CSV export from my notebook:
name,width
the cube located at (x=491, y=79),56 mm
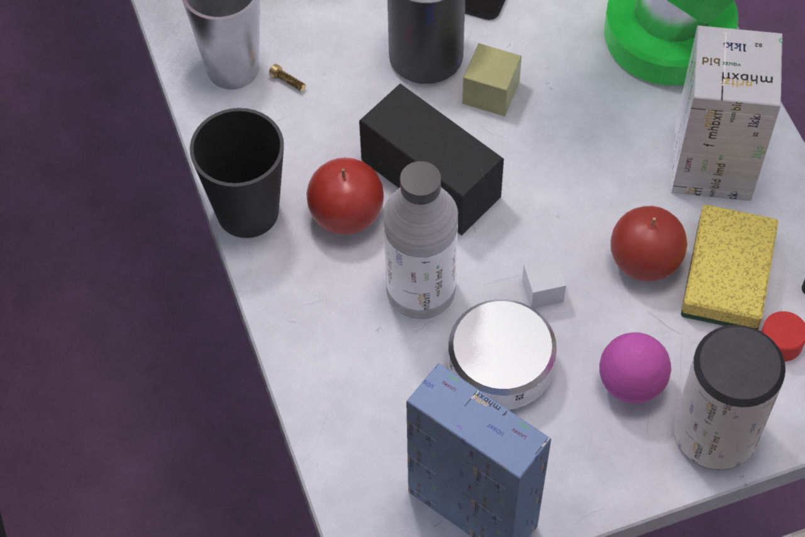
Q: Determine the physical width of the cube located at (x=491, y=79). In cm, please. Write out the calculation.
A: Actual size ~ 5.6 cm, as given
There's nothing to calculate: the width is 5.6 cm.
